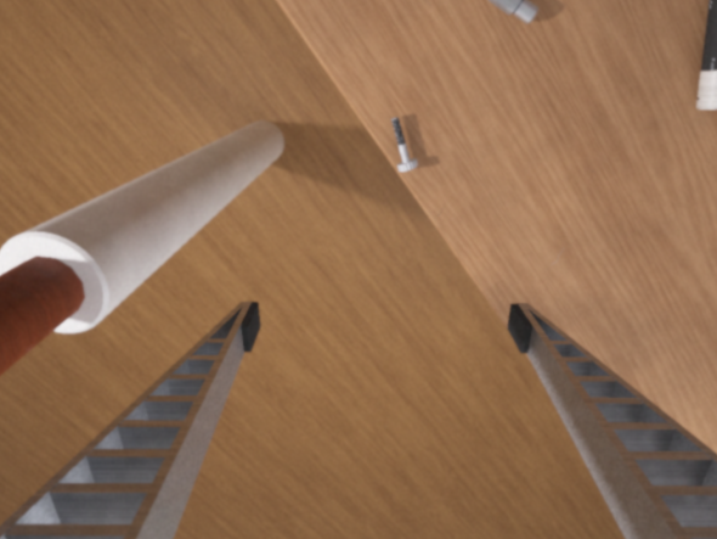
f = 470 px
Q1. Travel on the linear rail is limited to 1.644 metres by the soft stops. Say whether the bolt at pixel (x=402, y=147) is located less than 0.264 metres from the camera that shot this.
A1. no

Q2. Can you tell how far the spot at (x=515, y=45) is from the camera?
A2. 0.309 metres, roughly.

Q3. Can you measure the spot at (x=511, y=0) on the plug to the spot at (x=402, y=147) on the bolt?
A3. I'd say 0.109 metres.

